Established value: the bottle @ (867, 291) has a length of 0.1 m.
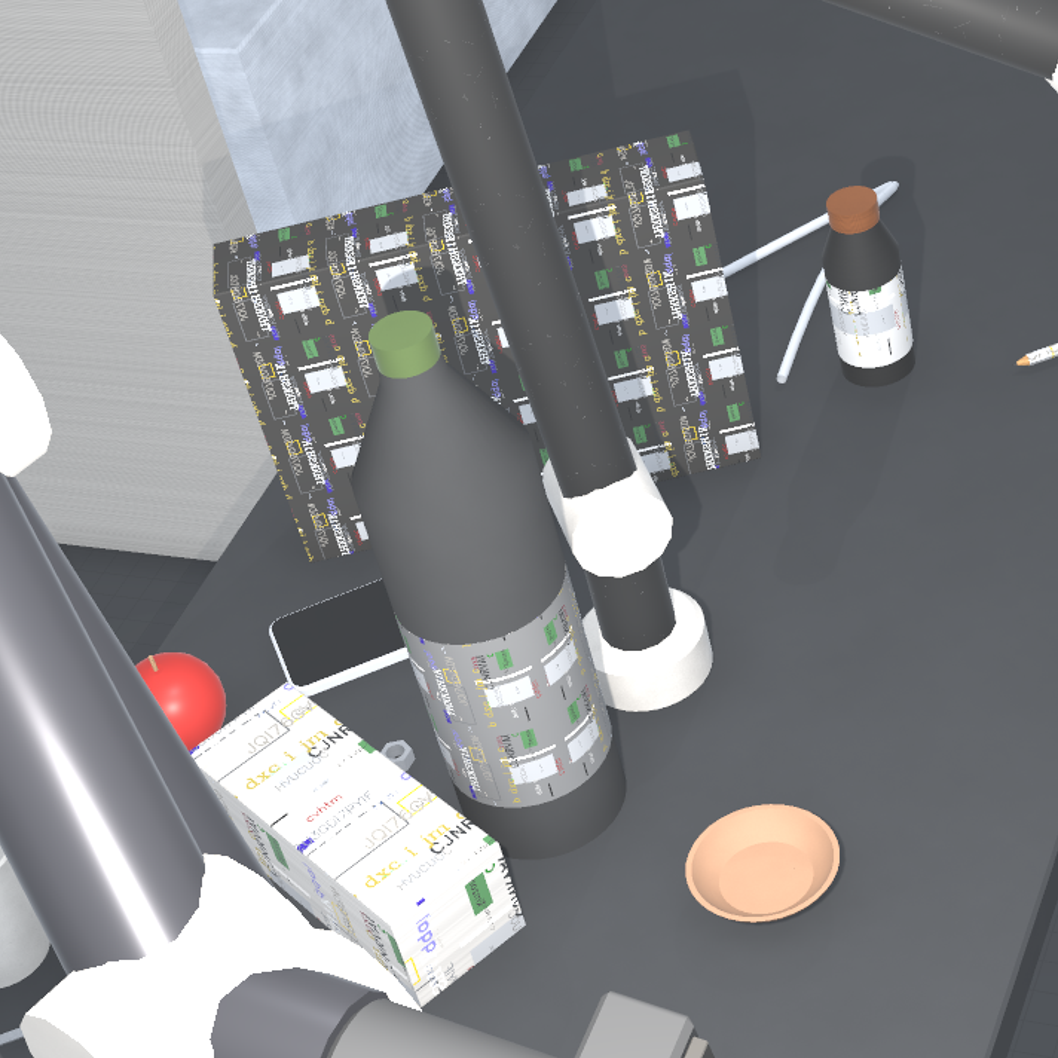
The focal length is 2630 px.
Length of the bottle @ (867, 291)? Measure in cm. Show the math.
Physical span = 10.0 cm, as given
So the length is 10.0 cm.
